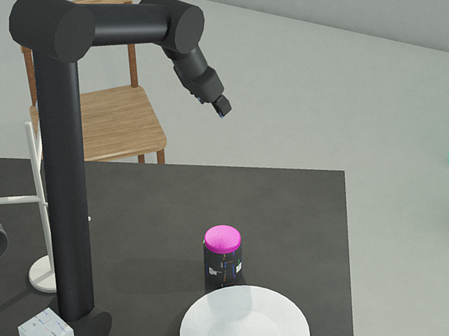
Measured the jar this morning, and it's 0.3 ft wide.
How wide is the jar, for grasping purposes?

0.3 ft wide.

